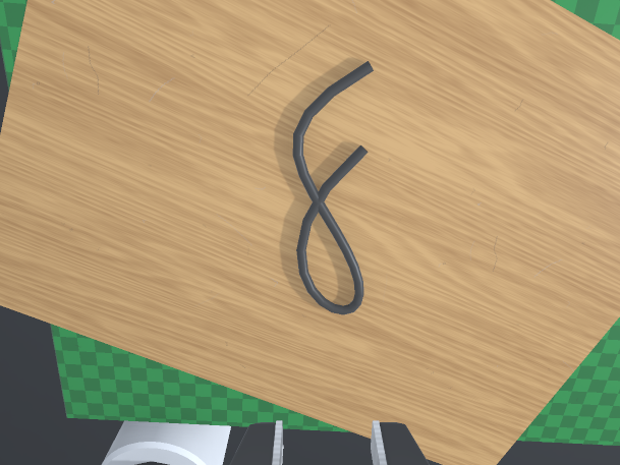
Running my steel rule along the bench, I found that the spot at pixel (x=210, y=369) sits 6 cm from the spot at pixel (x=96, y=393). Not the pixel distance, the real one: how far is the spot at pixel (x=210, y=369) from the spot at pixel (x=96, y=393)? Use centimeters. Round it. 6
